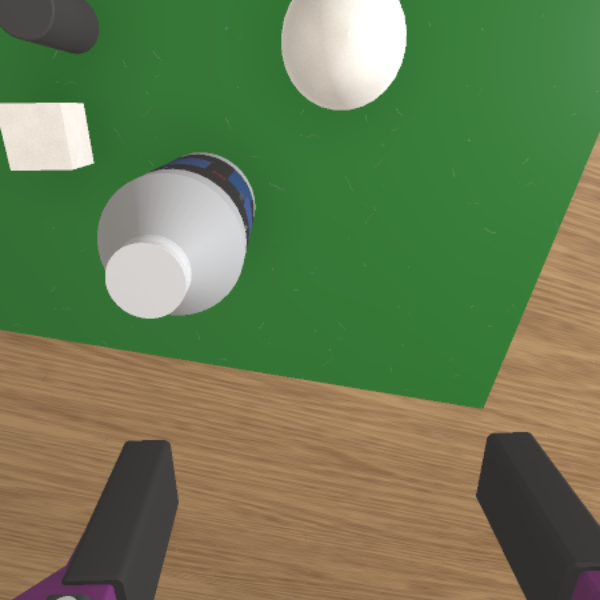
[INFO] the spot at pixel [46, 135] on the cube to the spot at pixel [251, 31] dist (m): 0.133
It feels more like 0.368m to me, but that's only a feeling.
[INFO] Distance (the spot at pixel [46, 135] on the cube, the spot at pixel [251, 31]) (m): 0.133
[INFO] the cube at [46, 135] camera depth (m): 0.278
